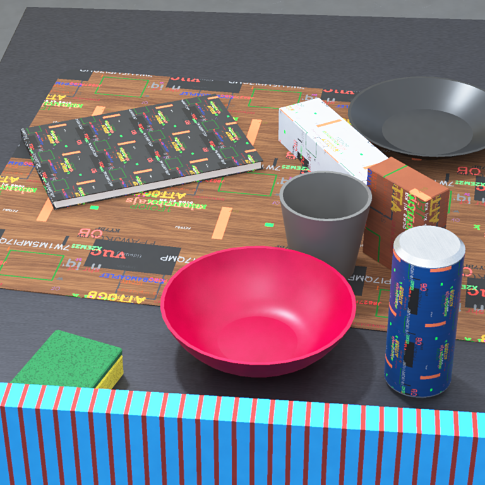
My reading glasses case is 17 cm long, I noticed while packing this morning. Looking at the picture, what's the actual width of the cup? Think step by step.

Depth ~ 121.0 cm
Endpoints: (282, 210), (363, 231)
Span in pixels = sqrt((363 - 282)**2 + (231 - 210)**2) = 84 px
Focal length ~ 1420 px
Physical span = depth * span in pixels / focal length = 121.0 * 84 / 1420 = 7.2 cm
